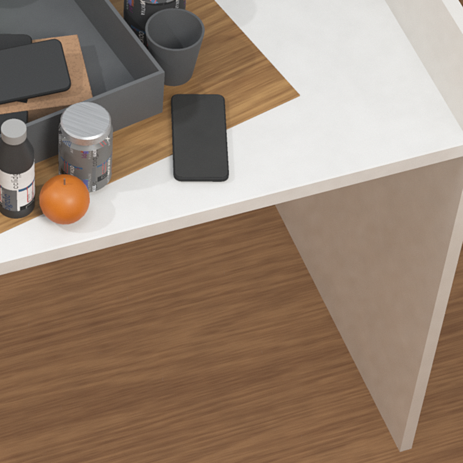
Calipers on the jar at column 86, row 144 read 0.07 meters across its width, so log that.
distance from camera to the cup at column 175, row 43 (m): 2.83
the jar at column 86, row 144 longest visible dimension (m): 0.11
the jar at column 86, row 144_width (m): 0.07
